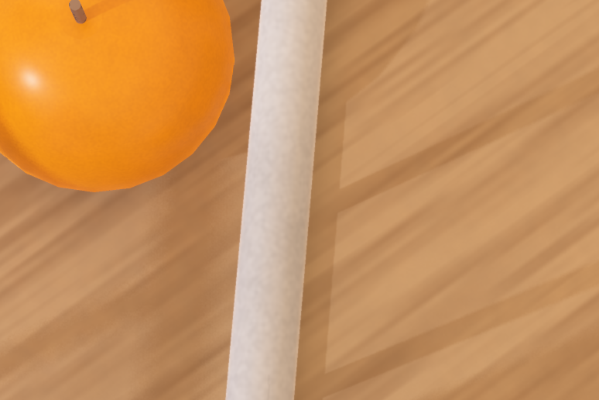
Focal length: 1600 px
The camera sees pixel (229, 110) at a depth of 404 mm.
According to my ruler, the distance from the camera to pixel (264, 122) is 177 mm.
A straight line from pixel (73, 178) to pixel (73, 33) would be 34 mm long.
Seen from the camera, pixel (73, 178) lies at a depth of 342 mm.
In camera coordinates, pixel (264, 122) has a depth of 177 mm.
